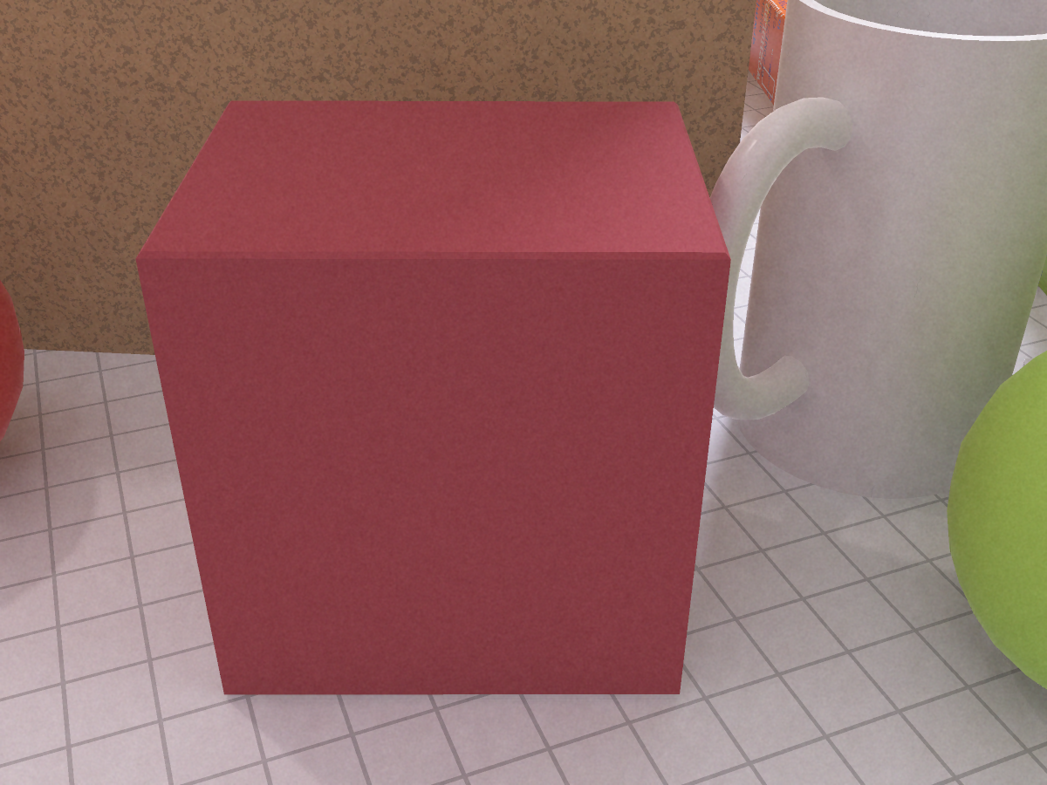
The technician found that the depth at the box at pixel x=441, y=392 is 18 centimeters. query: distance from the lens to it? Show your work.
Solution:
Distance ≈ 18.0 cm (your figure)
So the depth is 18.0 cm.
